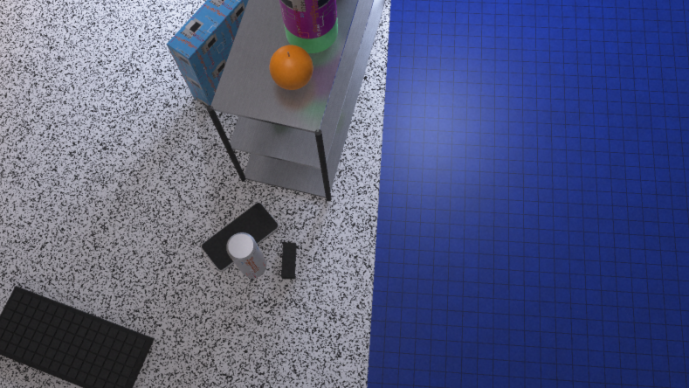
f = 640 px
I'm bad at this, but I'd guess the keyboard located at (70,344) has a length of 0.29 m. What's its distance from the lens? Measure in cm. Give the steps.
Physical size ~ 30.0 cm
Edge pixels: (0, 316), (139, 371)
Size in pixels = sqrt((139 - 0)**2 + (371 - 316)**2) = 149 px
Distance = focal length * physical size / size in pixels = 640 * 30.0 / 149 = 128.9 cm
